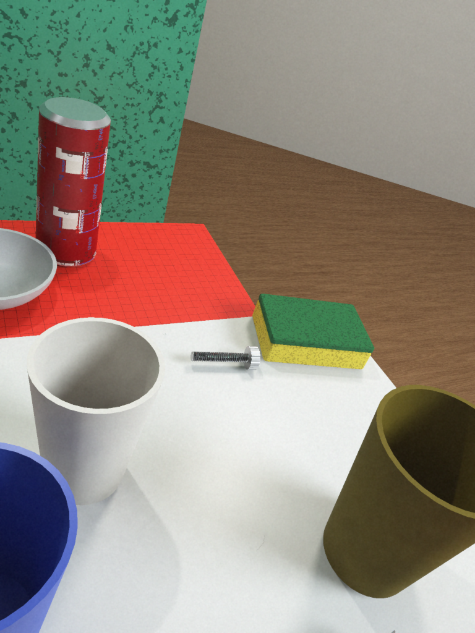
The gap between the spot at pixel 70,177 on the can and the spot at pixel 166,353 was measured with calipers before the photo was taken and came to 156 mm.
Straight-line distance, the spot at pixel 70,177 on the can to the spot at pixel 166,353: 156 mm.
